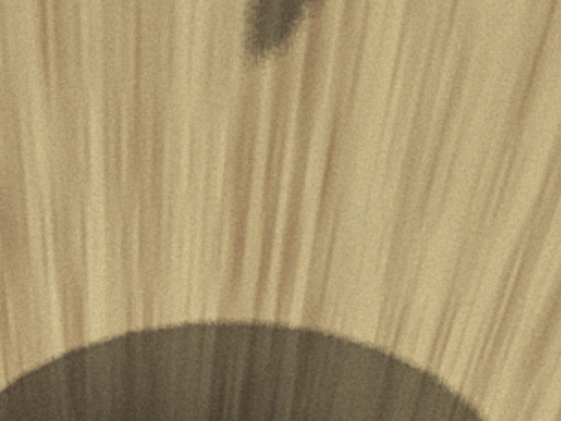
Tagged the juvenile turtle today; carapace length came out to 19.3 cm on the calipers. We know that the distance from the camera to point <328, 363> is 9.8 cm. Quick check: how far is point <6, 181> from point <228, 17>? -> It comes to 3.8 cm.
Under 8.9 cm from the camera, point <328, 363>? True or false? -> False
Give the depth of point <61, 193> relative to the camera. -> Depth: 8.4 cm.
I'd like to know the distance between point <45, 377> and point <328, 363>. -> It comes to 4.7 cm.
